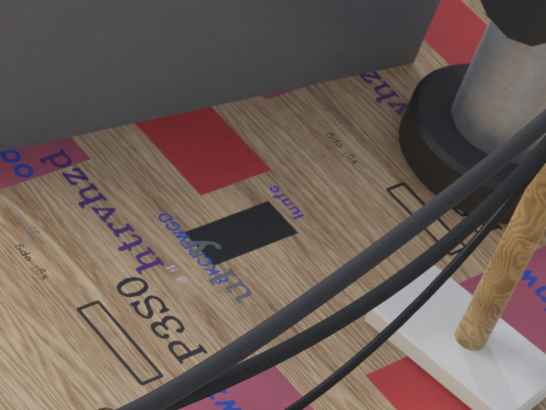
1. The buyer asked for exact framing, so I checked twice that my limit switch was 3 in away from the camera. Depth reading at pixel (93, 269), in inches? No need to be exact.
57 in.
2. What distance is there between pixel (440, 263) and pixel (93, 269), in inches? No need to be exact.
9 in.
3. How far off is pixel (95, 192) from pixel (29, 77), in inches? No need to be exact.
3 in.
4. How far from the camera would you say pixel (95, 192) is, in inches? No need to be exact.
59 in.
